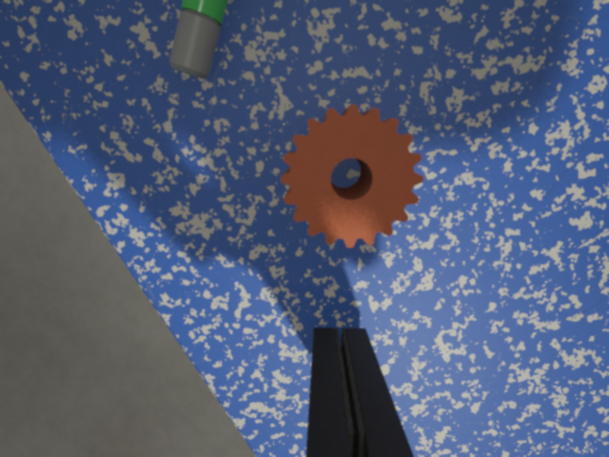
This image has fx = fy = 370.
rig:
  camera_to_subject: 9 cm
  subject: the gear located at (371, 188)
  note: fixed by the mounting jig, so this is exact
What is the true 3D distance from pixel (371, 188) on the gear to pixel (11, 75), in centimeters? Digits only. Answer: 11.1
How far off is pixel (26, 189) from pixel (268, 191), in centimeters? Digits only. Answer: 129.5
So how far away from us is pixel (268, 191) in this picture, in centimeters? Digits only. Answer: 11.5
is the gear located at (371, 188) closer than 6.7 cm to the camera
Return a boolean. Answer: false
